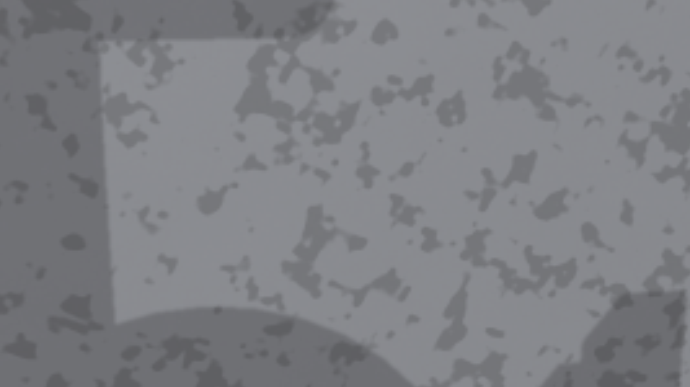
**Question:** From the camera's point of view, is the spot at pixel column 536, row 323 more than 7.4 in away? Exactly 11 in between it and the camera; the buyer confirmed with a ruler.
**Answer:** Yes

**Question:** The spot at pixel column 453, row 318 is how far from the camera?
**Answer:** Roughly 10.8 in

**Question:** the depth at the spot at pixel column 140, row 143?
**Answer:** Roughly 9.9 in

